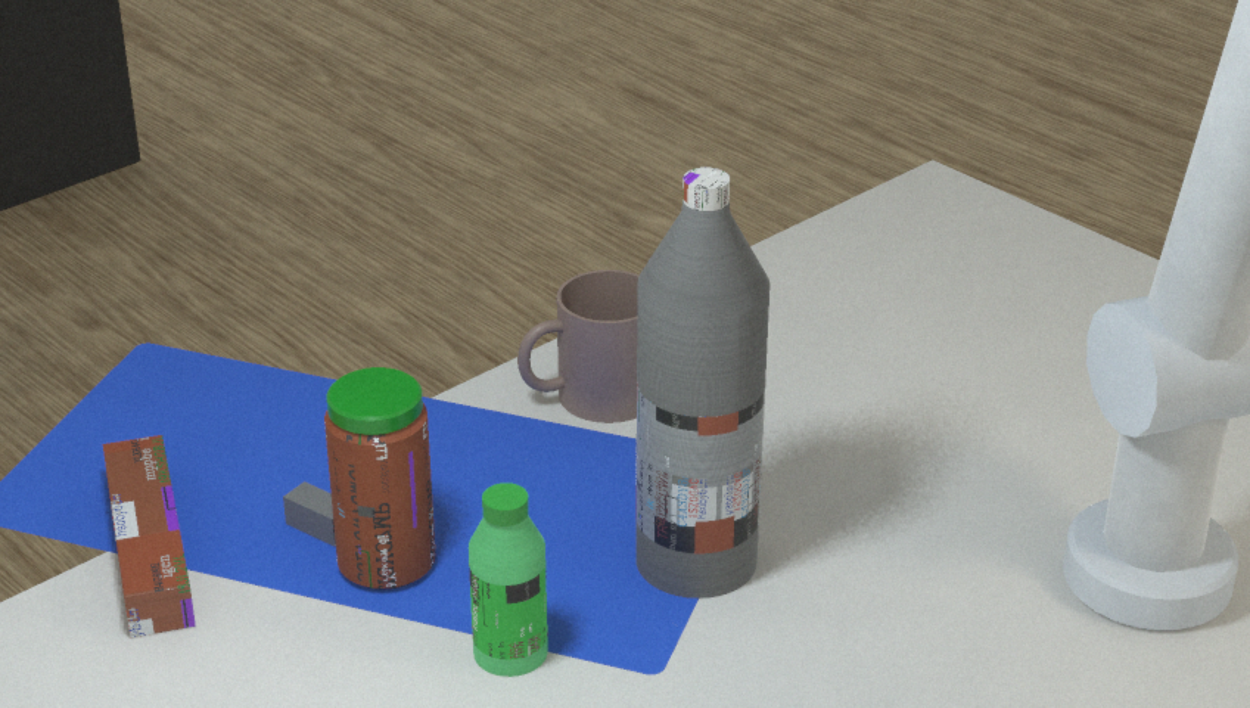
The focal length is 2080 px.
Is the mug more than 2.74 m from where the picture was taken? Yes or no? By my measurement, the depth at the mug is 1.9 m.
no
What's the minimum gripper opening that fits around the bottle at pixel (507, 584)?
about 0.06 m
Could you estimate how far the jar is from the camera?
about 1.66 m
